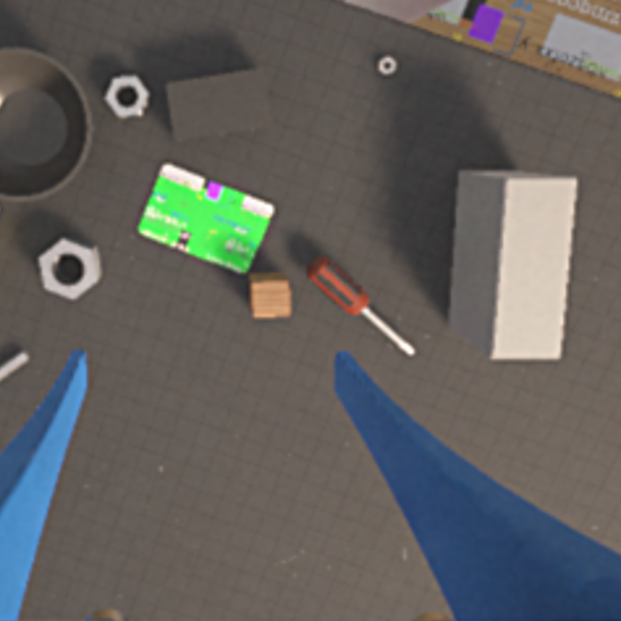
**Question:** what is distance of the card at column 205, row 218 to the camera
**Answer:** Approximately 42.3 cm

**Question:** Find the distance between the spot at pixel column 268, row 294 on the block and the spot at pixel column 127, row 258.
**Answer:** Approximately 10.8 cm

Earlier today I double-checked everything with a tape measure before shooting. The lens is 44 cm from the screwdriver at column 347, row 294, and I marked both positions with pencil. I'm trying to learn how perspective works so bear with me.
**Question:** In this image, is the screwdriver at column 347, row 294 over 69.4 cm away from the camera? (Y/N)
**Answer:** N

